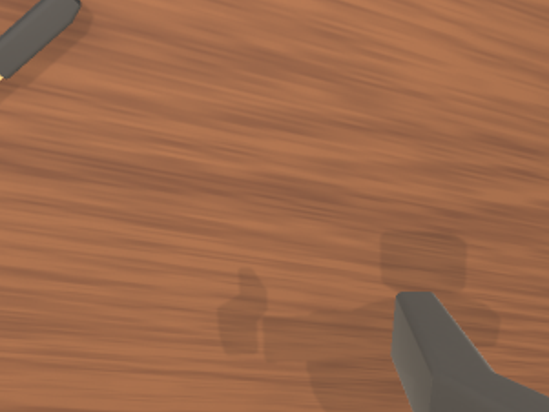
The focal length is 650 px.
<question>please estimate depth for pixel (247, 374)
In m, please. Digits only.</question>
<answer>0.341</answer>
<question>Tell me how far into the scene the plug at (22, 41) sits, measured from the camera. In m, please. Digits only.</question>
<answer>0.215</answer>
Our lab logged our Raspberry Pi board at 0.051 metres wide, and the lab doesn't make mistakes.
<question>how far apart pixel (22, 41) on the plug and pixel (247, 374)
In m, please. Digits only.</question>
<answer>0.202</answer>
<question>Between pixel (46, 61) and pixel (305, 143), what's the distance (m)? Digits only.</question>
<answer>0.109</answer>
